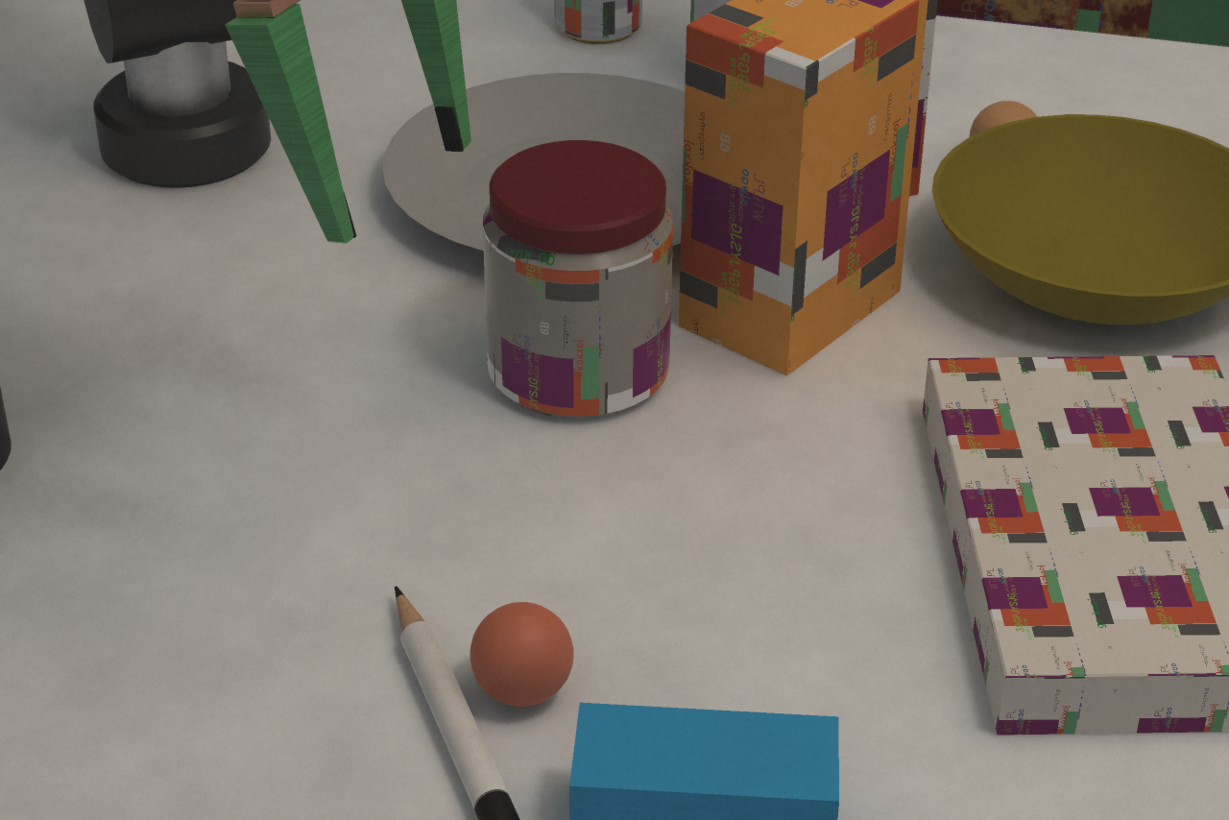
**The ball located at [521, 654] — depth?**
85.6 cm.

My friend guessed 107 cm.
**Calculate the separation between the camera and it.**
85.6 cm.

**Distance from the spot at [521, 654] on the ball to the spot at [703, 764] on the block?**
9.3 cm.

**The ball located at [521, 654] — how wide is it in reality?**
4 cm.

